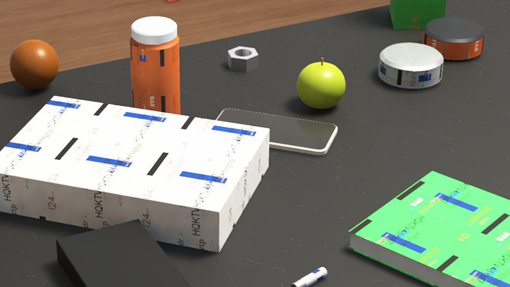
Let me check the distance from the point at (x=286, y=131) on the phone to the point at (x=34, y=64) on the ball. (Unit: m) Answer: 0.35
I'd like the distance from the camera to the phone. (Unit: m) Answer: 1.48
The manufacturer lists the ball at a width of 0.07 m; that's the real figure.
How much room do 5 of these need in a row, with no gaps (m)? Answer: 0.35
